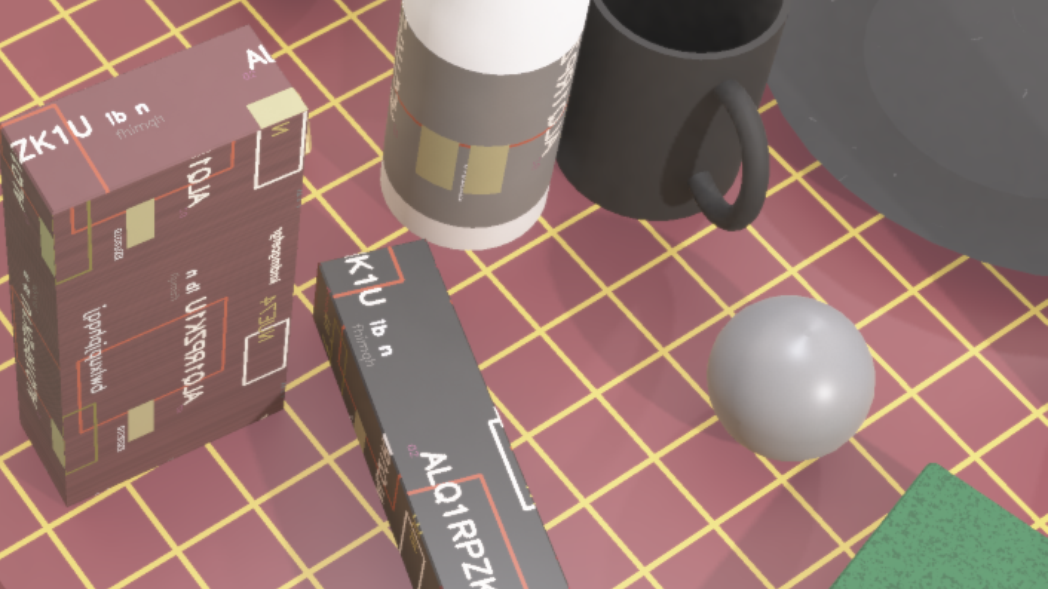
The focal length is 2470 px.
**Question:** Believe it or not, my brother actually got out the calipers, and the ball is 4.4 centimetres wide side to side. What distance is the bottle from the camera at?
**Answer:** 65.7 centimetres

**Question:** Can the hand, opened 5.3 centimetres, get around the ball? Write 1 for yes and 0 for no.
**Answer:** 1

